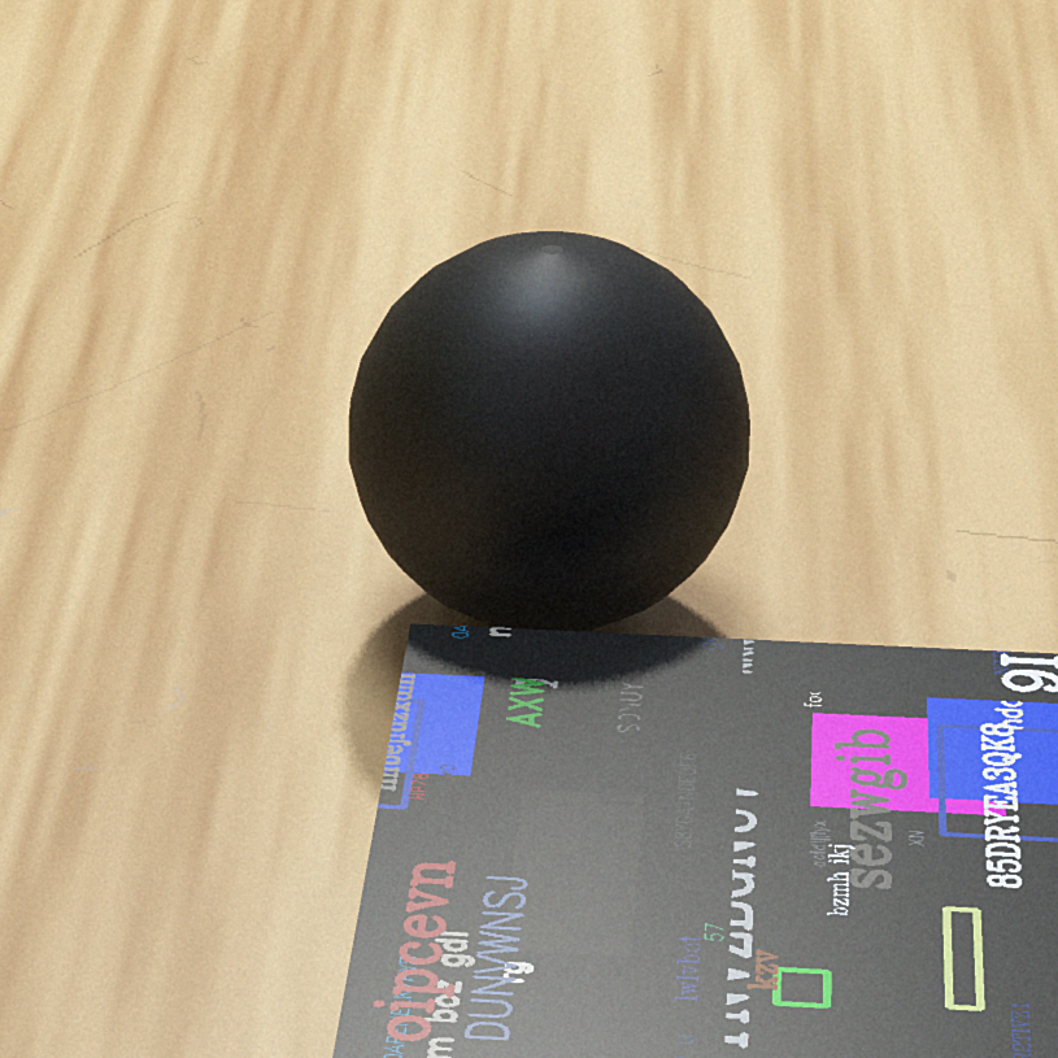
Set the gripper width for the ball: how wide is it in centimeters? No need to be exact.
4 centimeters or so.

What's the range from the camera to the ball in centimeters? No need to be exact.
Approximately 45 centimeters.

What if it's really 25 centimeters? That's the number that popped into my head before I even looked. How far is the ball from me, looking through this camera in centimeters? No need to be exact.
Close to 45 centimeters.

